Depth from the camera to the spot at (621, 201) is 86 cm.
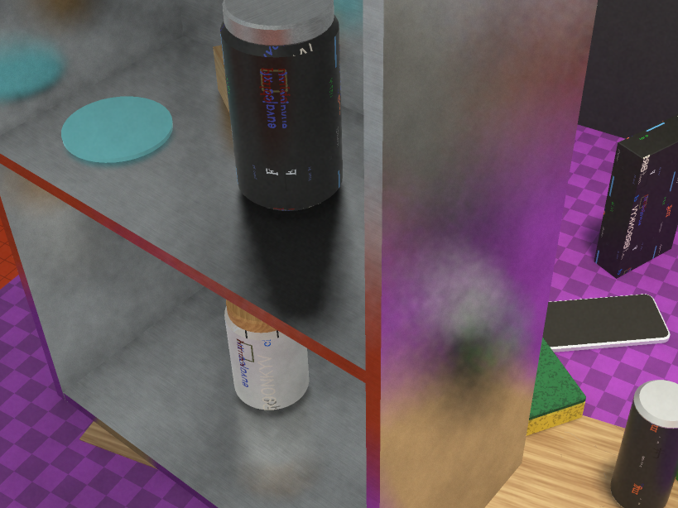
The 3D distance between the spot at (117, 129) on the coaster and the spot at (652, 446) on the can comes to 41.2 cm.
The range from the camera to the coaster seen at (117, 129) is 65 cm.
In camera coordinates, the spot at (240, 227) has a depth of 57.8 cm.
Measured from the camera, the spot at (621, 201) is 86 cm away.
